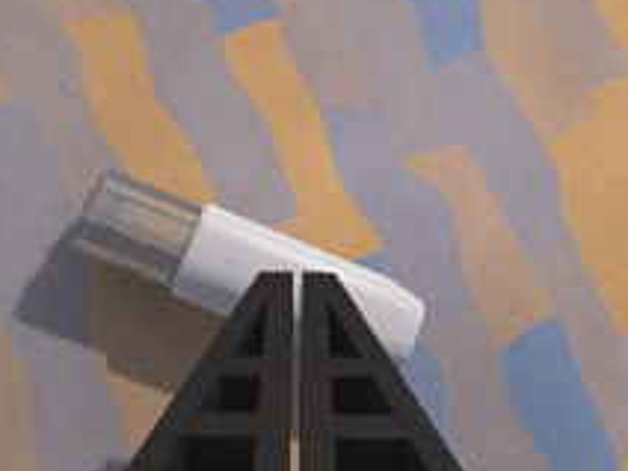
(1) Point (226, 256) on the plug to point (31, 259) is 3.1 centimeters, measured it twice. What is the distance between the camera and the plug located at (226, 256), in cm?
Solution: 10.6 centimeters.
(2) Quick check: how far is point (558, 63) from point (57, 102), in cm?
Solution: 8.7 centimeters.
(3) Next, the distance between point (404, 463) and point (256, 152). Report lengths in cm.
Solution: 6.6 centimeters.
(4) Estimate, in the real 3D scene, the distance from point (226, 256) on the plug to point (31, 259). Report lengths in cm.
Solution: 3.1 centimeters.
